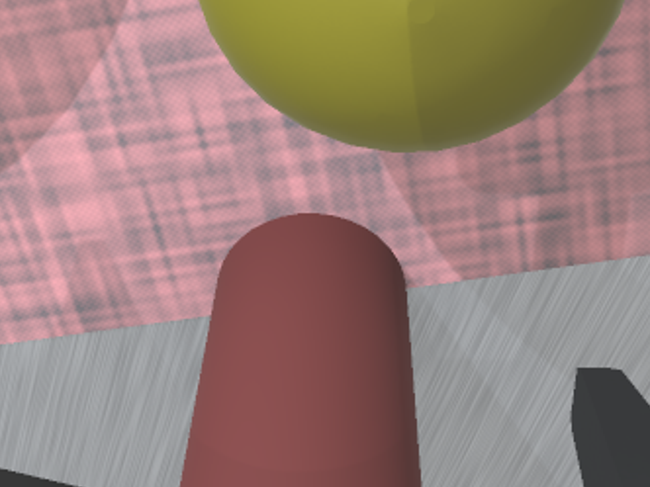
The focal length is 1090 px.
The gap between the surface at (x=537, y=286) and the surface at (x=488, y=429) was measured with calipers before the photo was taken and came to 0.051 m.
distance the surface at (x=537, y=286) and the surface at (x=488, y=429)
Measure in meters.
0.051 m
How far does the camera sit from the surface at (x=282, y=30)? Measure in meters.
About 0.171 m
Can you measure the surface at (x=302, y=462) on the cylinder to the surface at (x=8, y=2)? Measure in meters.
About 0.126 m
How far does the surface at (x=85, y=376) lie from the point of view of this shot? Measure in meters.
About 0.309 m
